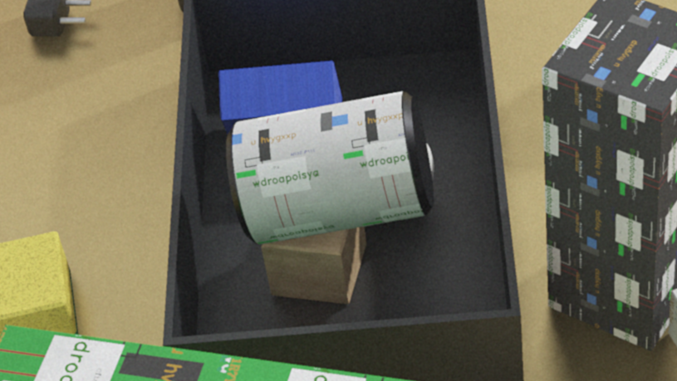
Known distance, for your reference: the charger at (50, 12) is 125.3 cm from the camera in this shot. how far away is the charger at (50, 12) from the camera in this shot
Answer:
The charger at (50, 12) sits 125.3 cm from the camera.
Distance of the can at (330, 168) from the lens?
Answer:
The can at (330, 168) sits 99.2 cm from the camera.
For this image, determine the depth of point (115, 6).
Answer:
The range from the camera to point (115, 6) is 128.7 cm.
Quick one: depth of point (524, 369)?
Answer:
Point (524, 369) sits 102.7 cm from the camera.
